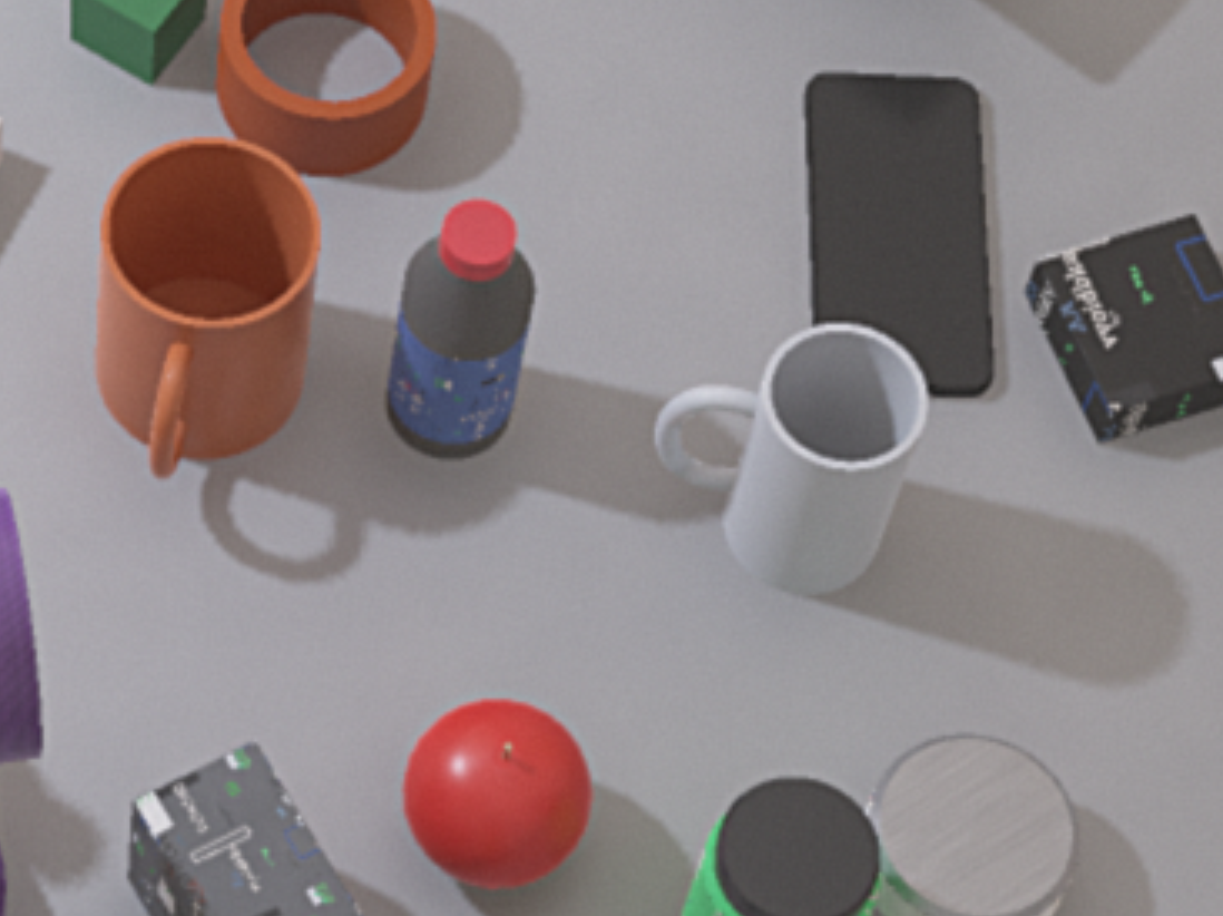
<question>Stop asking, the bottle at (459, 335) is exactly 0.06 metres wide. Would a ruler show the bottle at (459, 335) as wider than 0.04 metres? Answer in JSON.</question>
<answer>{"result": true}</answer>
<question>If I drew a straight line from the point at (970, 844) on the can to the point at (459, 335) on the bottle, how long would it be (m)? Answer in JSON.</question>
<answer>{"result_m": 0.33}</answer>
